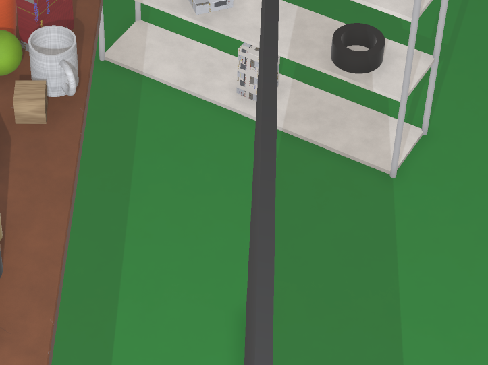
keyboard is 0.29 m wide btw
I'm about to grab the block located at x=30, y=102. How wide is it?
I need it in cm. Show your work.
Depth ≈ 217.0 cm
Edges: (13, 102), (47, 102)
Size in the image = 47 - 13 = 34 px
Focal length ≈ 1560 px
Physical size = depth * size in the image / focal length = 217.0 * 34 / 1560 = 4.7 cm
